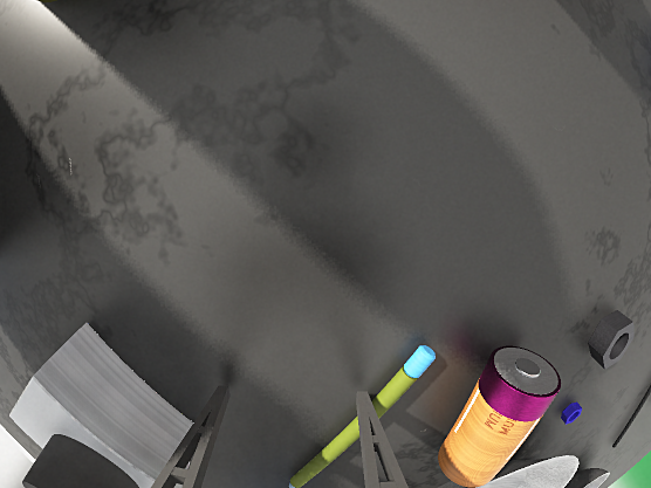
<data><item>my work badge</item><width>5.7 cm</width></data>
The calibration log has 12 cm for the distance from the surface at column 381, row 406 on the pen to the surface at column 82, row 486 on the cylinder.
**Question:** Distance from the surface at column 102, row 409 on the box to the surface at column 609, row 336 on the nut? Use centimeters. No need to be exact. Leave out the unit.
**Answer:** 23

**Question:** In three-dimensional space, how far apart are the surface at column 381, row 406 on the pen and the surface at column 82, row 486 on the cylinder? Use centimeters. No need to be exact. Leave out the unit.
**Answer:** 12

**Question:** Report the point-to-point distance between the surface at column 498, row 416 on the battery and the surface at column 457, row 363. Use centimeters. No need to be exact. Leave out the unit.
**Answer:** 3

